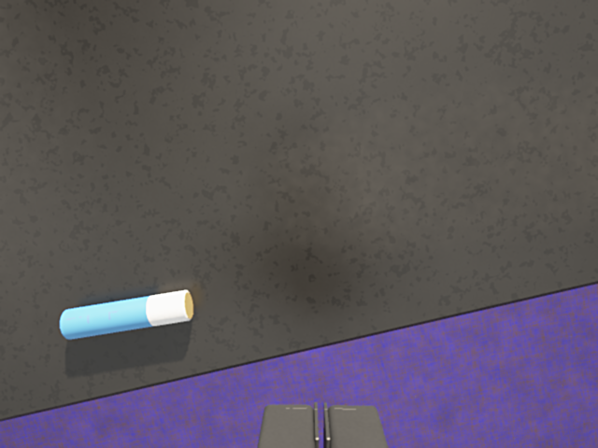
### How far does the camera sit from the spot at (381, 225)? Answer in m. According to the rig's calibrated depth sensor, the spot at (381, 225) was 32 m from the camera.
It looks closer to 0.149 m, so I'd double-check that 32 m.

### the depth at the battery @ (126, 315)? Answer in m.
0.143 m

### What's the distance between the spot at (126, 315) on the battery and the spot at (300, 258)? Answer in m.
0.063 m

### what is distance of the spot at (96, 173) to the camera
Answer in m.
0.147 m

